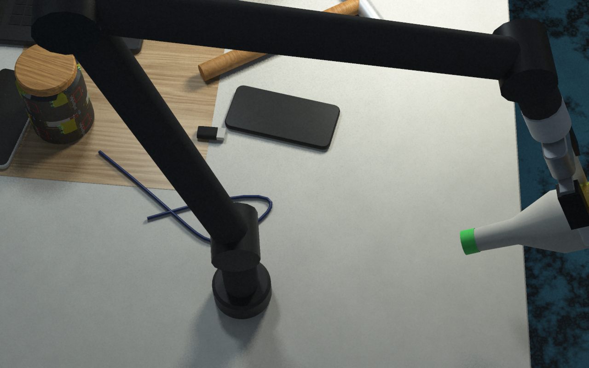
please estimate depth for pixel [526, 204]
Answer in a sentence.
The camera is 247.7 centimeters from pixel [526, 204].
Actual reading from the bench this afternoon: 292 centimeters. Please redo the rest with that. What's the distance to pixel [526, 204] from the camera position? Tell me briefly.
292 centimeters from the camera.
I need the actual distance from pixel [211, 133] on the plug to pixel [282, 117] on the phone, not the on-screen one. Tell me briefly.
Straight line: 12 centimeters.
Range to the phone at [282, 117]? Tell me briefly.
Depth: 183.9 centimeters.
